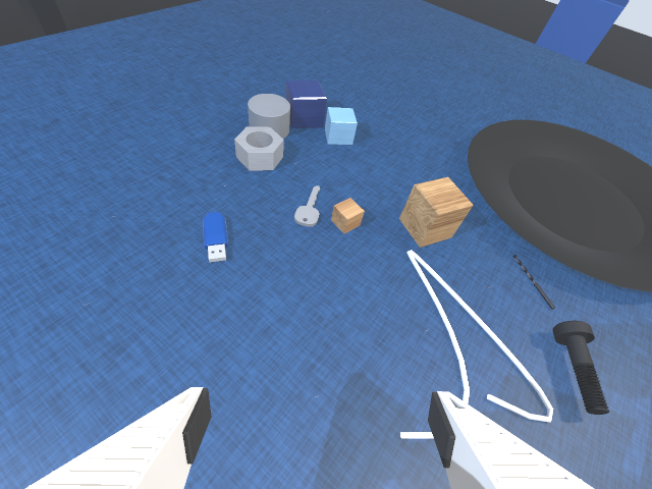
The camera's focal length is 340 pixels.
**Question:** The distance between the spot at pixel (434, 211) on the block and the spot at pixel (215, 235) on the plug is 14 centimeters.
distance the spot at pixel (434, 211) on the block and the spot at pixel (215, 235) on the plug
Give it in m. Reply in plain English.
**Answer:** A string stretched from the spot at pixel (434, 211) on the block to the spot at pixel (215, 235) on the plug would measure 0.14 meters.

